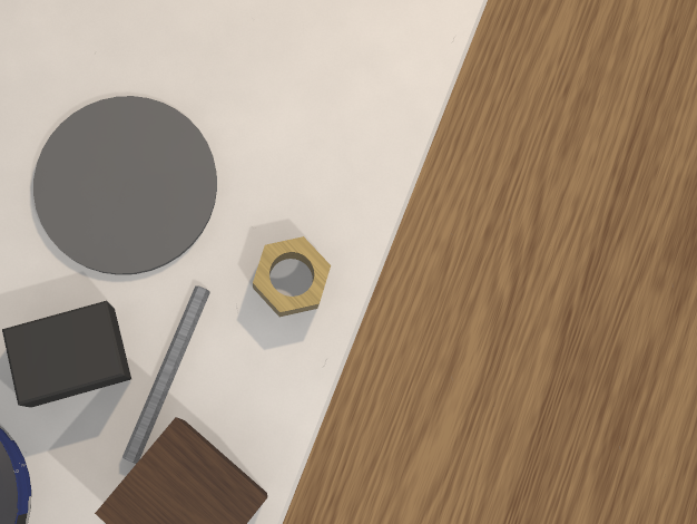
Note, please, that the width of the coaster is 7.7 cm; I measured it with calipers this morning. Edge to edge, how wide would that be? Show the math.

Real size = 7.7 cm (given)
There's nothing to calculate: the width is 7.7 cm.
